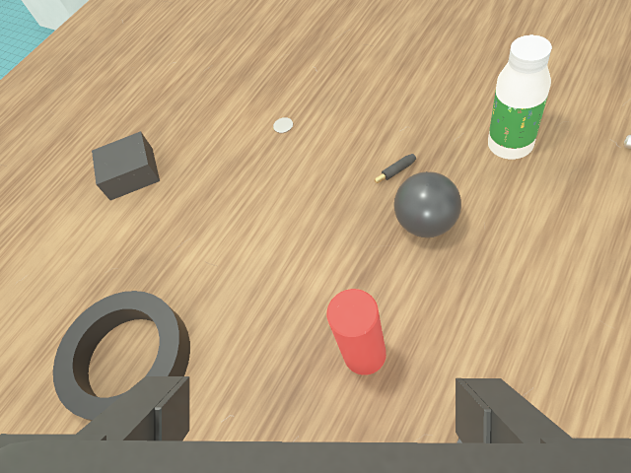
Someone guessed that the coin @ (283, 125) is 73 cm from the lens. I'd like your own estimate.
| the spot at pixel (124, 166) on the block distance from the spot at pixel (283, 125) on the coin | 17.3 cm |
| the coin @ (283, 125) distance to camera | 55.3 cm |
